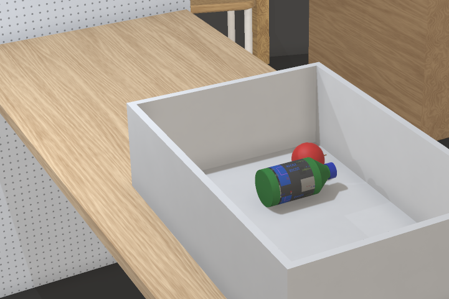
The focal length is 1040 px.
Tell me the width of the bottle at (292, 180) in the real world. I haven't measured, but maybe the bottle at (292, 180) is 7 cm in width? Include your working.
Depth ~ 185.9 cm
Edges: (291, 161), (301, 198)
Size in the image = sqrt((301 - 291)**2 + (198 - 161)**2) = 38 px
Actual size = depth * size in the image / focal length = 185.9 * 38 / 1040 = 6.8 cm
